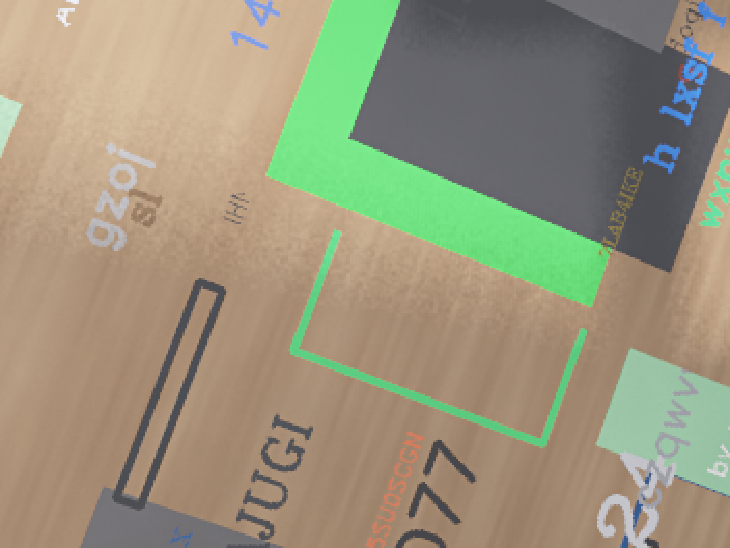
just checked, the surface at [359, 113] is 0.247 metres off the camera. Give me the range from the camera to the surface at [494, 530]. 0.244 metres.
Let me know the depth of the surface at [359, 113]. 0.247 metres.
